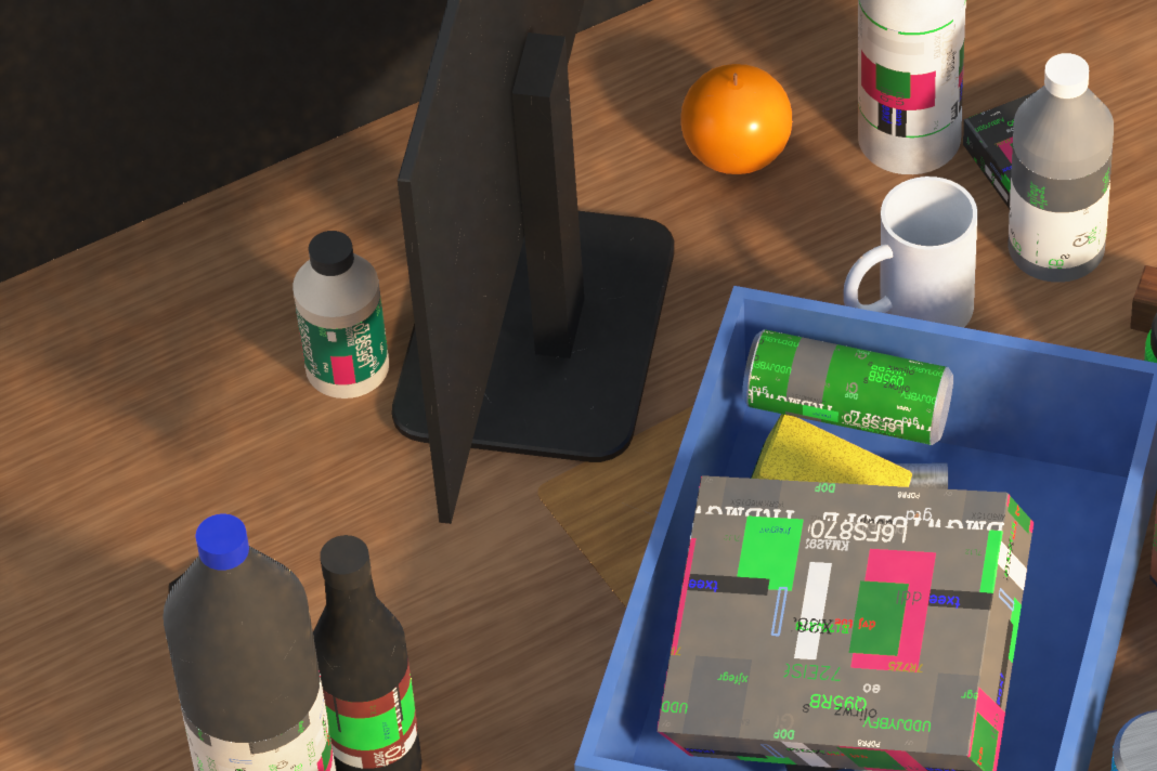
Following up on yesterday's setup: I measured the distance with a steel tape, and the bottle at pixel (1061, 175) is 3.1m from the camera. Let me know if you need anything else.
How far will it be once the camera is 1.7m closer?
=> 1.4m
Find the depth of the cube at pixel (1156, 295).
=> 3.14m
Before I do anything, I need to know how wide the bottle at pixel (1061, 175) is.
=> 0.07m
